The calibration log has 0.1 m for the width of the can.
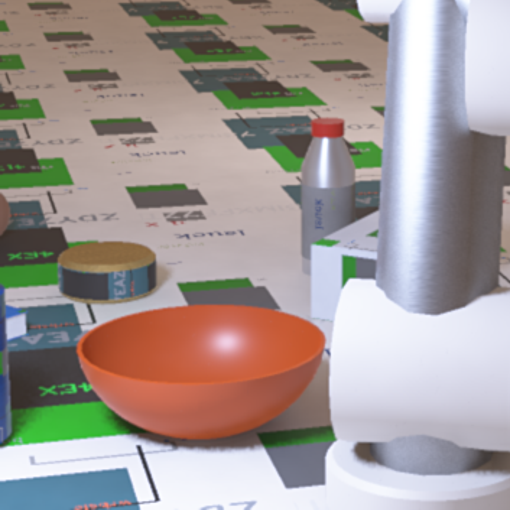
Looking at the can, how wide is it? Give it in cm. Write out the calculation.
Real size = 10.0 cm (from the question)
No estimate is needed, so the answer is 10.0 cm.
